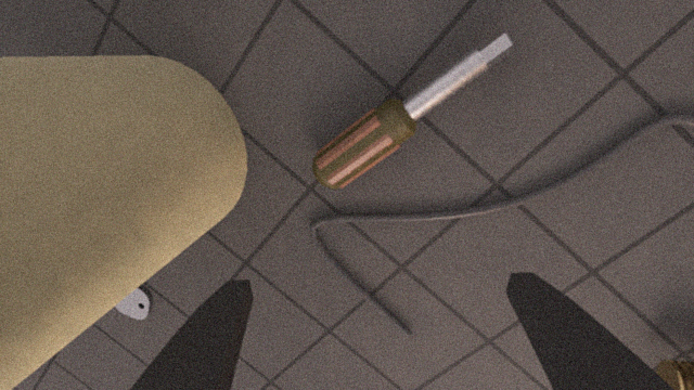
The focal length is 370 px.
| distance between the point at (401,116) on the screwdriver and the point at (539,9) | 2.3 inches |
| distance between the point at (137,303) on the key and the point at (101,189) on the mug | 5.8 inches |
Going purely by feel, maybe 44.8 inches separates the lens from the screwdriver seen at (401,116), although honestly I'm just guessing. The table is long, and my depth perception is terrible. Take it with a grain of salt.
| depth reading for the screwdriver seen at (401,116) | 5.3 inches |
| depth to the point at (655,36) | 4.9 inches |
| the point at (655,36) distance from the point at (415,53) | 3.1 inches |
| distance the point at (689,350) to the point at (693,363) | 0.6 inches |
